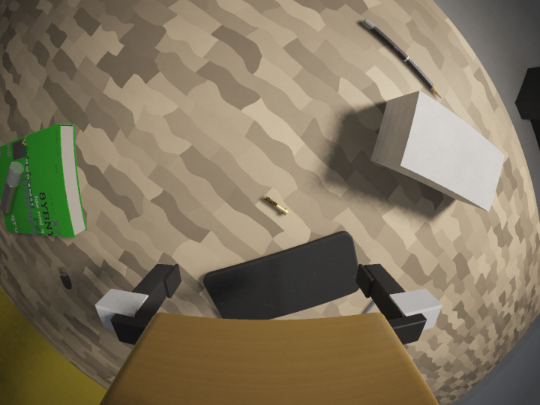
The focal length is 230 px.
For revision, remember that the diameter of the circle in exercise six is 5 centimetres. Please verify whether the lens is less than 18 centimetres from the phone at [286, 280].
No.
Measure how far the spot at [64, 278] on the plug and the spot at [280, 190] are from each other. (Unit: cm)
30
